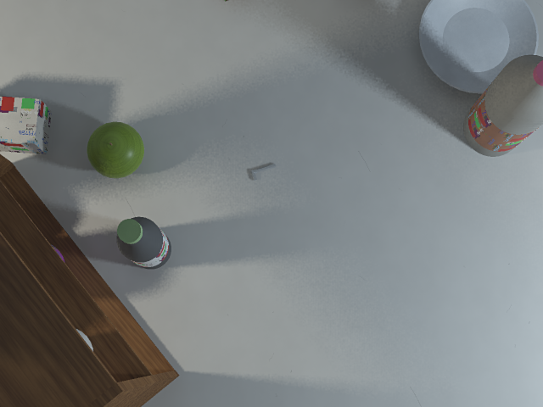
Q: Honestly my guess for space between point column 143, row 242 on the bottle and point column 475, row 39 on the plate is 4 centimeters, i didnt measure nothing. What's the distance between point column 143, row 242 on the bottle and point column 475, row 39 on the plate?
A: roughly 61 centimeters
